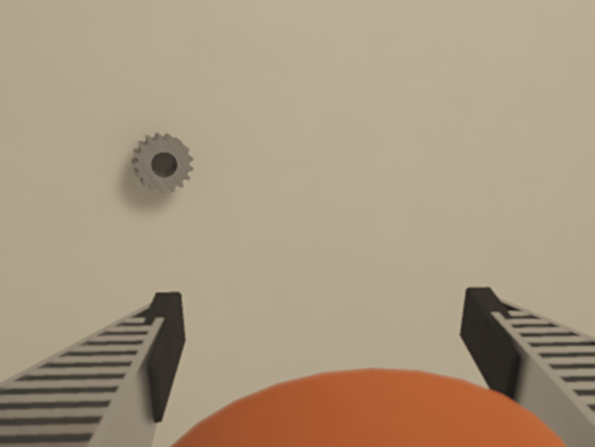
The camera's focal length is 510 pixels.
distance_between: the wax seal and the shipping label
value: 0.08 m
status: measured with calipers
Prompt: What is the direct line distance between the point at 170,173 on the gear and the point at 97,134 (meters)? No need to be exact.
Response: ~0.04 m

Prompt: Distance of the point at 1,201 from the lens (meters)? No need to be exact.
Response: ~0.27 m

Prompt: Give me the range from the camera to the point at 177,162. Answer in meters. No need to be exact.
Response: ~0.28 m

